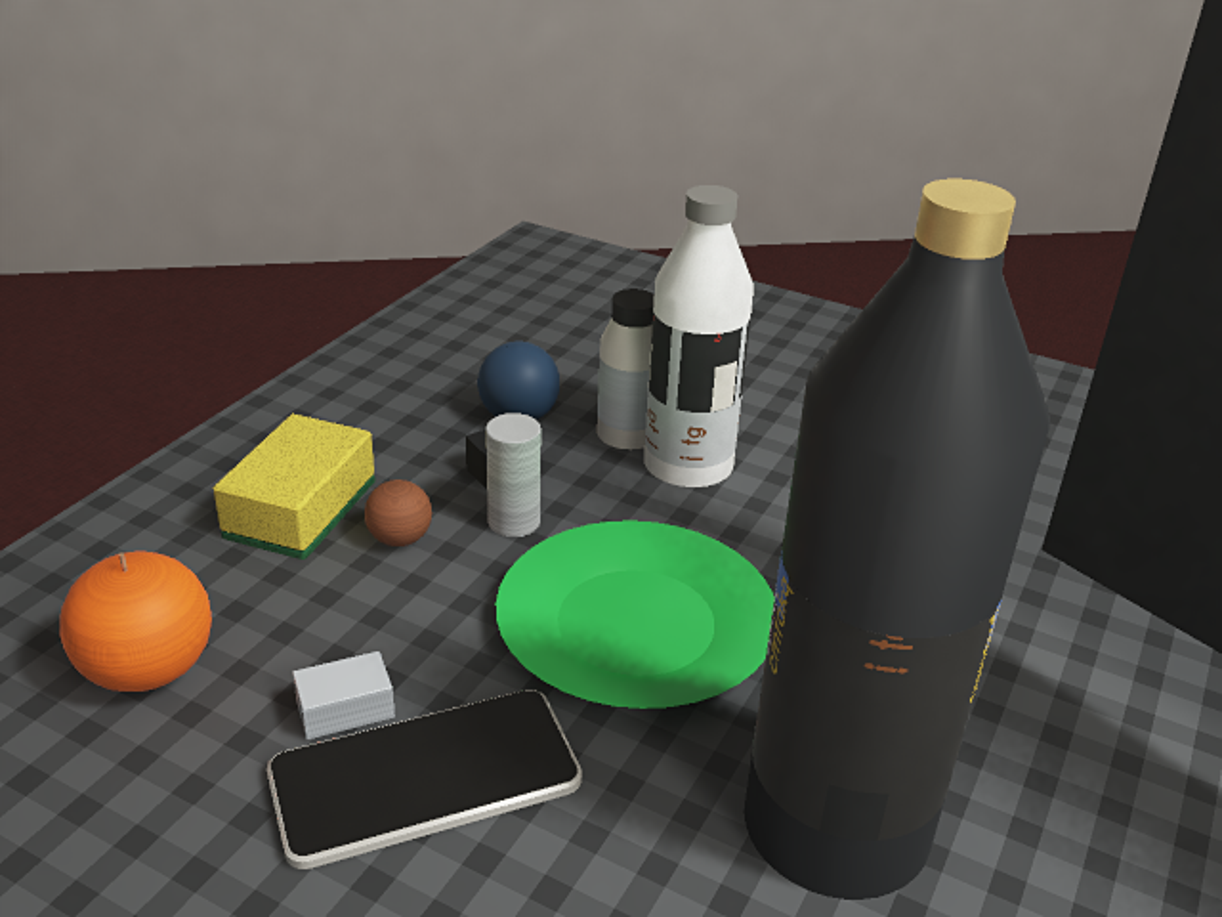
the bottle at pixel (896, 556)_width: 3.3 in
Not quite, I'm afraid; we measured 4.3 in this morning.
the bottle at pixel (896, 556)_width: 4.3 in
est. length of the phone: 7.1 in
